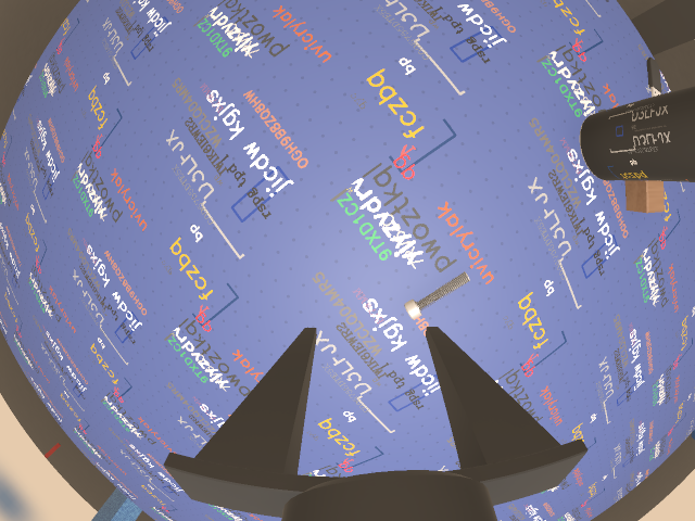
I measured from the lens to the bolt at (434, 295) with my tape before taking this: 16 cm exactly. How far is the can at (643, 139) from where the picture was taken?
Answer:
The camera is 8.4 cm from the can at (643, 139).
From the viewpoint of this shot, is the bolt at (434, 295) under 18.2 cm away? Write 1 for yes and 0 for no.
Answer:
1
